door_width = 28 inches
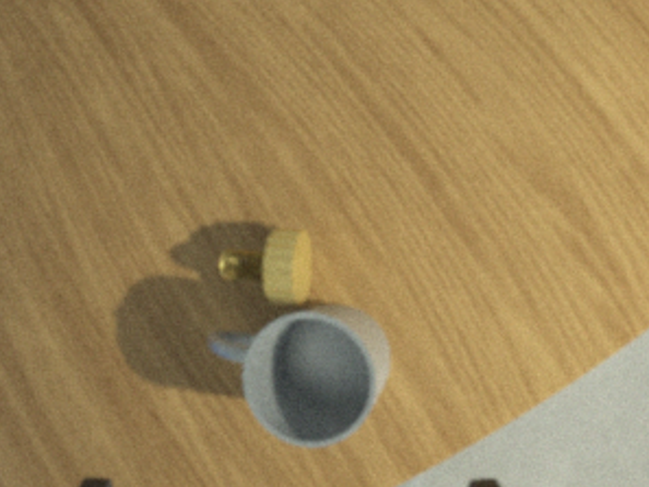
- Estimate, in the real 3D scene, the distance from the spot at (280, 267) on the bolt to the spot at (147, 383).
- 6.2 inches
